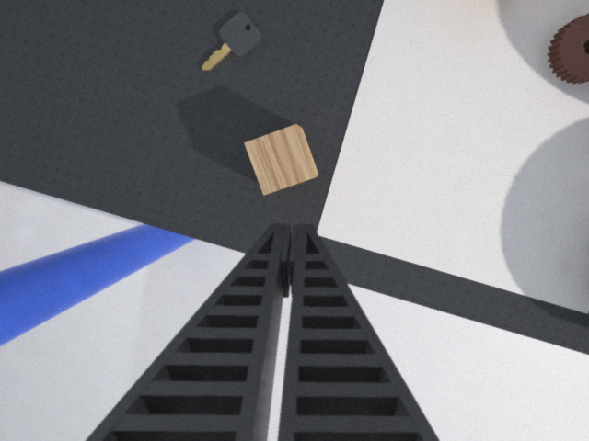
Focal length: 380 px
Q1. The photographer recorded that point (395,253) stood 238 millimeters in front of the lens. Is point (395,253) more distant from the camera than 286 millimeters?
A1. No

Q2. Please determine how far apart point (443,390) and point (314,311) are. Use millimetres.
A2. 1101 millimeters

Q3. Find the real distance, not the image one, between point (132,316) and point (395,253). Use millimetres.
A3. 1018 millimeters

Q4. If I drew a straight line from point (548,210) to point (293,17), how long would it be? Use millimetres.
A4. 195 millimeters

